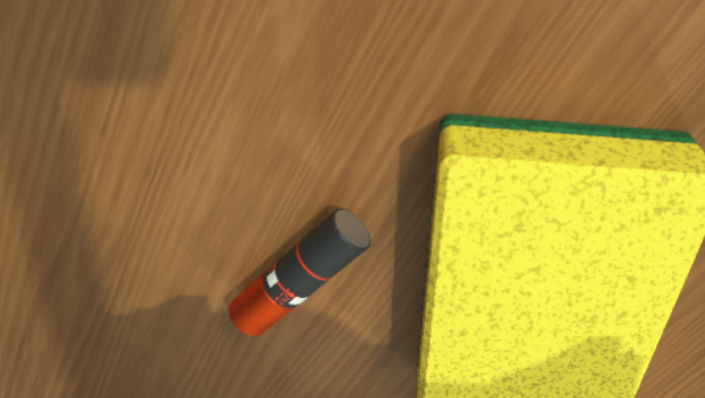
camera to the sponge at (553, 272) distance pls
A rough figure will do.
About 6 in from the camera.

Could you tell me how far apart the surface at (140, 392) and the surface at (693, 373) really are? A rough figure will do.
I'd say 8 in.

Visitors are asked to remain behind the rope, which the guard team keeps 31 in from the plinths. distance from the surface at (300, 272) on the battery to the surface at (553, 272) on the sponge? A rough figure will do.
Looks like 3 in.

